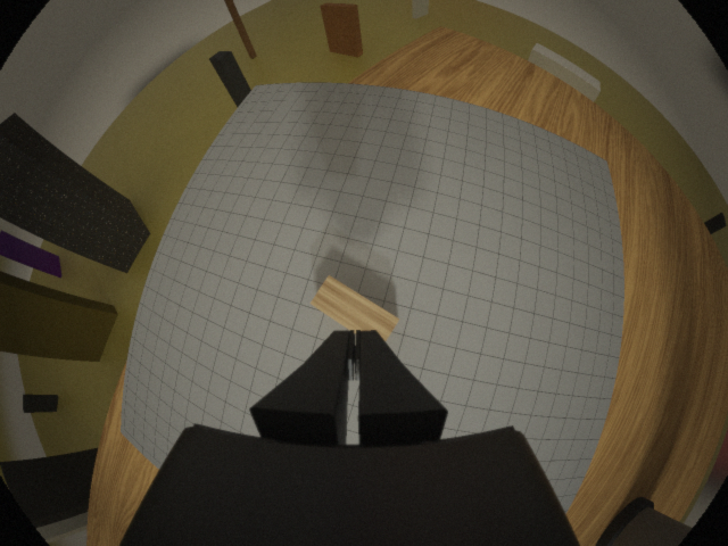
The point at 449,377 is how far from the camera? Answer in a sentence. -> I'd estimate 15.2cm.
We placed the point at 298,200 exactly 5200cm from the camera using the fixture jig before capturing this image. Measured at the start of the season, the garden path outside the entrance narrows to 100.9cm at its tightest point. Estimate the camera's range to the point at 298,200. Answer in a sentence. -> I think there's been a mix-up: it looks like 19.5cm, not 5200cm.
